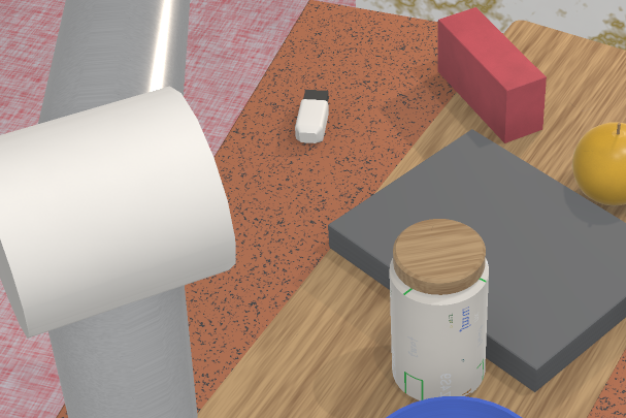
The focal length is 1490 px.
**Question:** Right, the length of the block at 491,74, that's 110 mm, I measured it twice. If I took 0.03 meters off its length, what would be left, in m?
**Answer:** 0.08

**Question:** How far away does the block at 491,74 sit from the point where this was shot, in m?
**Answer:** 1.04

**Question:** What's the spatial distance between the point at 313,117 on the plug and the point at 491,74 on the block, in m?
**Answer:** 0.13

